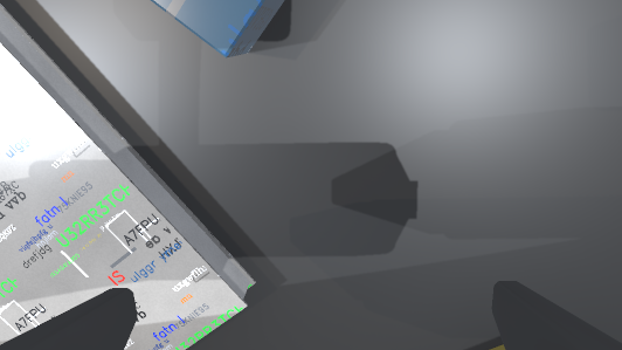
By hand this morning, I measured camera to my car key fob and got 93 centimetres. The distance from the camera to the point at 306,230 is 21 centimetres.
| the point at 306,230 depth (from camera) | 21 centimetres |
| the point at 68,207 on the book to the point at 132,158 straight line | 3 centimetres |
